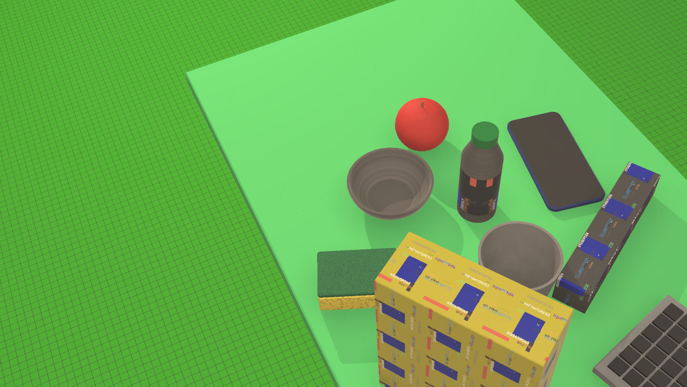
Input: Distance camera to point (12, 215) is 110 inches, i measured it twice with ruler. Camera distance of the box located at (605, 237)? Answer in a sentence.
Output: That's 49.6 inches.
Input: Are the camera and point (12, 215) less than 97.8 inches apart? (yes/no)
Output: no
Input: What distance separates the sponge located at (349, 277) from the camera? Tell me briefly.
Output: 49.3 inches from the camera.
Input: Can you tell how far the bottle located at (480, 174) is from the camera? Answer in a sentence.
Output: It's 49.6 inches away.
